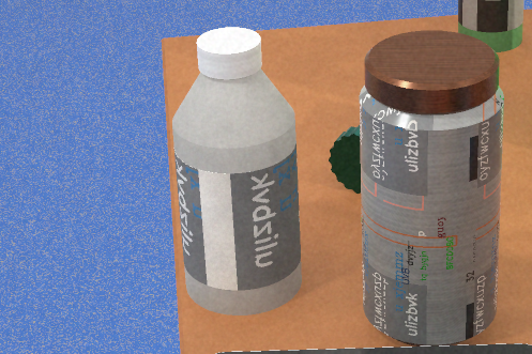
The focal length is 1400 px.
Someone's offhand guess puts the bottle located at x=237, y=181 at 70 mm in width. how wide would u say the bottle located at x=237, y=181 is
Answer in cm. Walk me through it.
Distance from the camera ~ 67.2 cm
Edges: (176, 174), (296, 168)
Span in the image = sqrt((296 - 176)**2 + (174 - 168)**2) = 120 px
True span = distance from the camera * span in the image / focal length = 67.2 * 120 / 1400 = 5.8 cm
